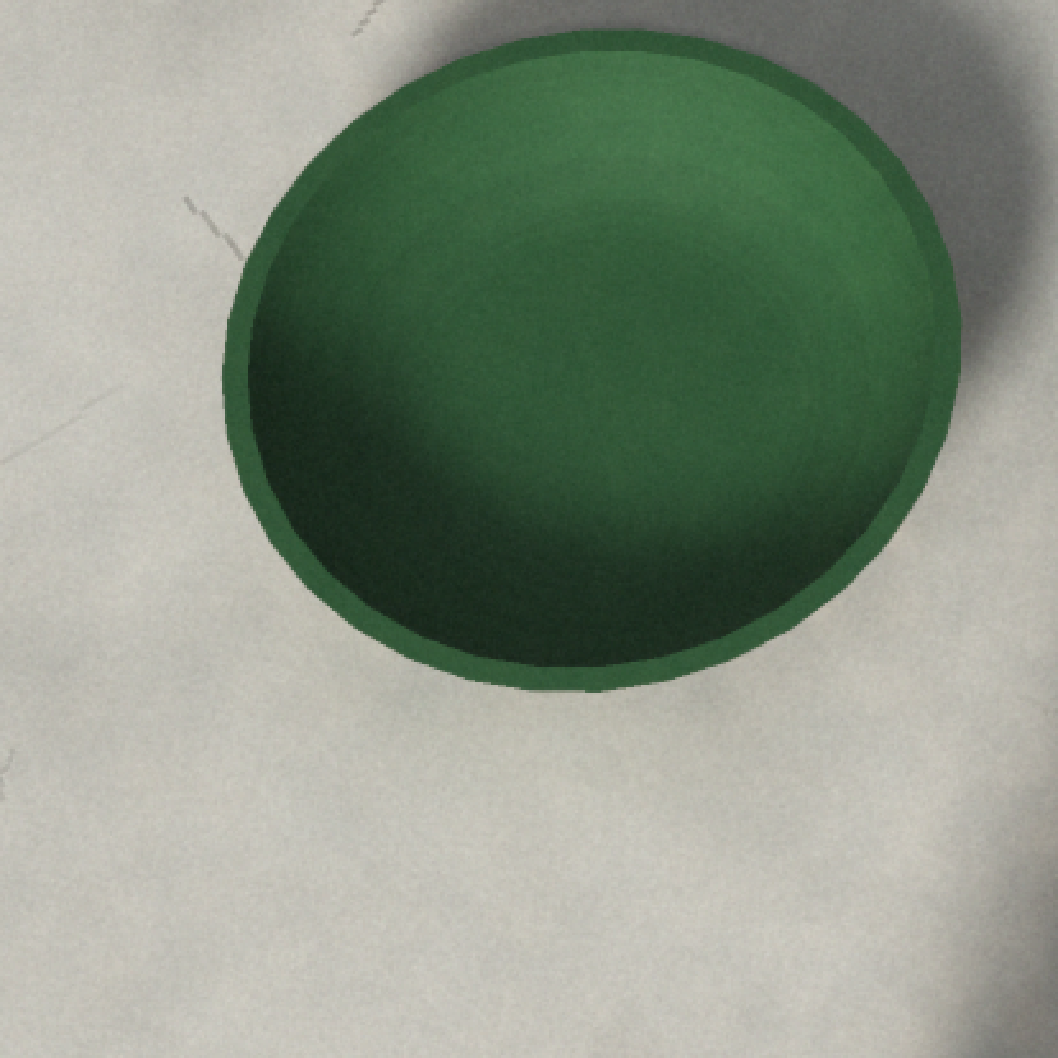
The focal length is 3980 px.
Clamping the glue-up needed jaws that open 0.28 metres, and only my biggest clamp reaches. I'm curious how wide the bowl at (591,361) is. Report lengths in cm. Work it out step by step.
Depth ≈ 46.1 cm
Opposite edges: (223, 361), (959, 361)
Apparent size = 959 − 223 = 736 px
Actual size = depth × apparent size / focal length = 46.1 × 736 / 3980 = 8.5 cm
